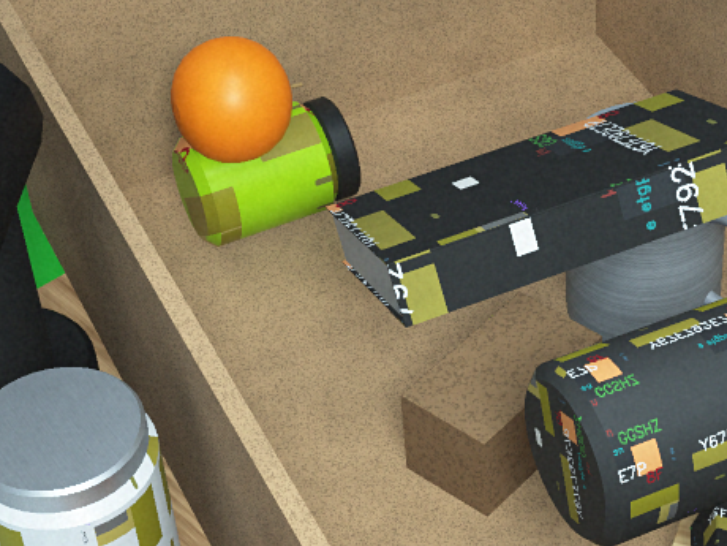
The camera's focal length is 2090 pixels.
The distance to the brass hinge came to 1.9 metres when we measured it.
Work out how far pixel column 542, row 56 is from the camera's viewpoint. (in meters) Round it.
Roughly 1.38 metres.
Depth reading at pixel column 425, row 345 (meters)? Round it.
Roughly 1.19 metres.
